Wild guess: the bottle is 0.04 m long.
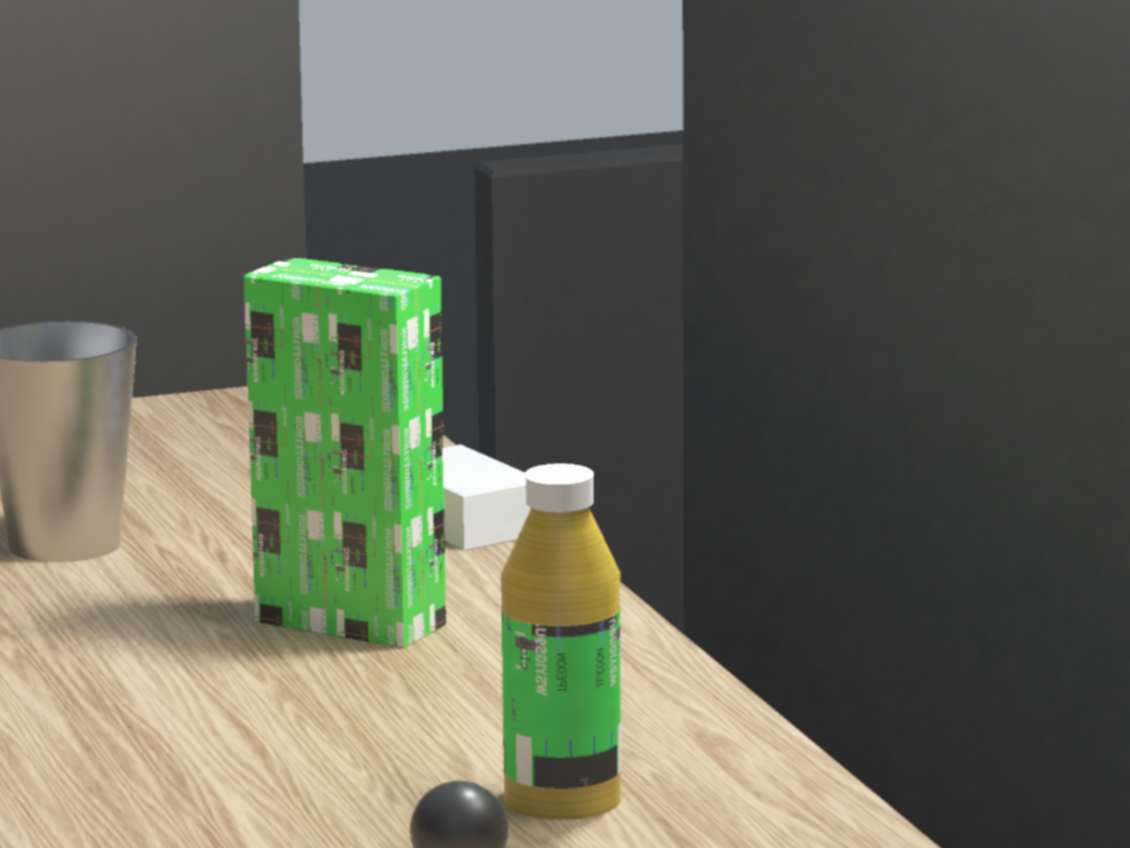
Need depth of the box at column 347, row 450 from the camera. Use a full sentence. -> The distance from the camera to the box at column 347, row 450 is 2.21 m.
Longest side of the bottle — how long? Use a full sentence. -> The span of the bottle along its longest direction is 0.16 m.
